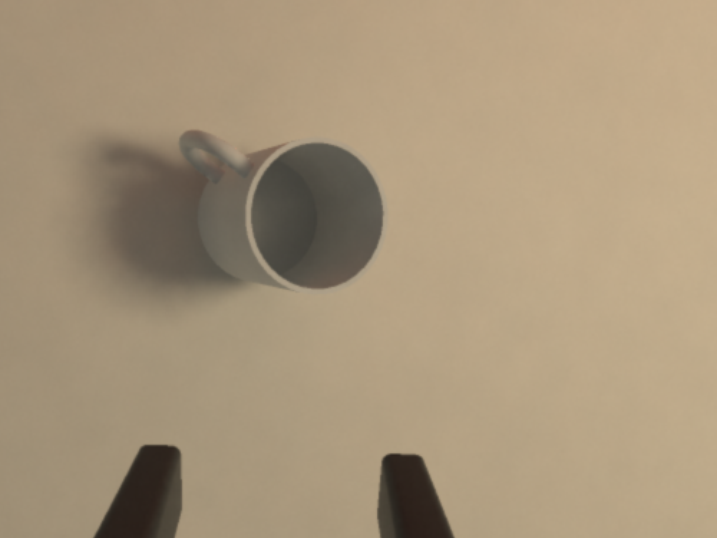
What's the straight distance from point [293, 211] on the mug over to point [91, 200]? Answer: ~131 millimeters.
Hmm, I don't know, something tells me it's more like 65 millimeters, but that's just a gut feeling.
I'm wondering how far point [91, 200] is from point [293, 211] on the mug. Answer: ~131 millimeters.
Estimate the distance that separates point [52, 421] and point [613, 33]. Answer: ~517 millimeters.
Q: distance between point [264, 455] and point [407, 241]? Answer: ~182 millimeters.
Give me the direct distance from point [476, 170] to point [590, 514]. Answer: ~312 millimeters.
